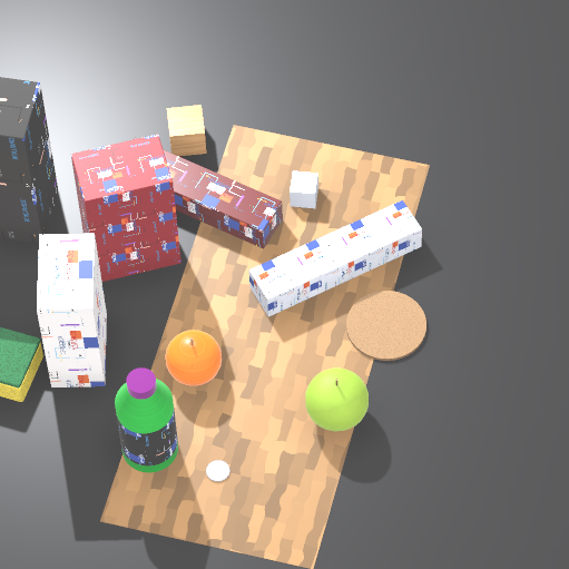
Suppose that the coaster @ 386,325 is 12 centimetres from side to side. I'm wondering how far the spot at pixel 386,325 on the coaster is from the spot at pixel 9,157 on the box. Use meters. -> It comes to 0.62 metres.
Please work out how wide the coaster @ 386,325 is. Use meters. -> You said it's 0.12 metres.
